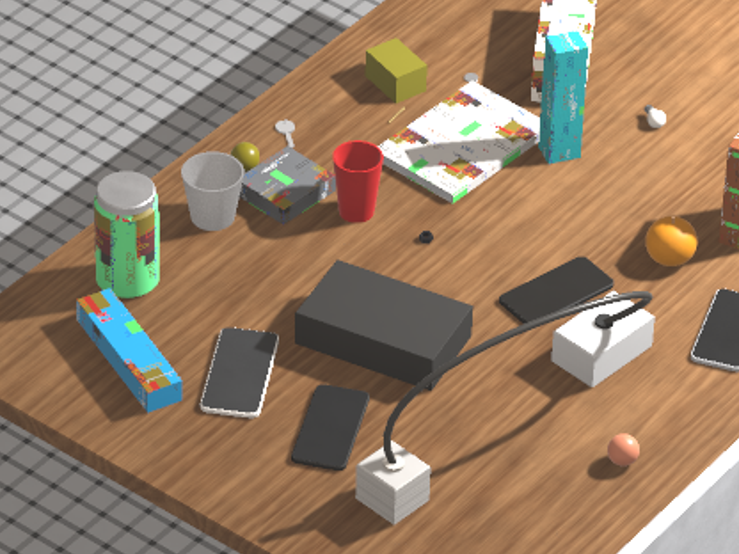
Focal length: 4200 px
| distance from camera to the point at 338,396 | 5.27 m |
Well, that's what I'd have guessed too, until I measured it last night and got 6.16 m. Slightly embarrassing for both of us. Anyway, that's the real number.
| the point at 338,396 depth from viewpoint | 6.16 m |
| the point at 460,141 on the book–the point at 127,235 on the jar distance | 0.64 m |
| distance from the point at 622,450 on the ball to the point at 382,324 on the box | 0.42 m |
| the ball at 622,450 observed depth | 6.04 m |
